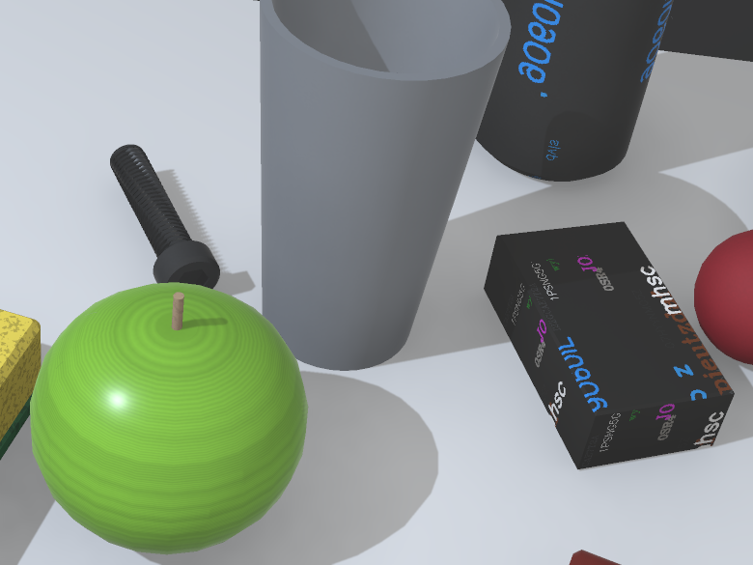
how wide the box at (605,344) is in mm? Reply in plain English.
My estimate is 50 millimeters.
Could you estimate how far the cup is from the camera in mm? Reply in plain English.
Around 370 millimeters.
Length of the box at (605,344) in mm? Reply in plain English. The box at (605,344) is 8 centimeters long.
You said it's 80 millimeters.
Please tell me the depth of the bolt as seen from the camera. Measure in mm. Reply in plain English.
452 millimeters.
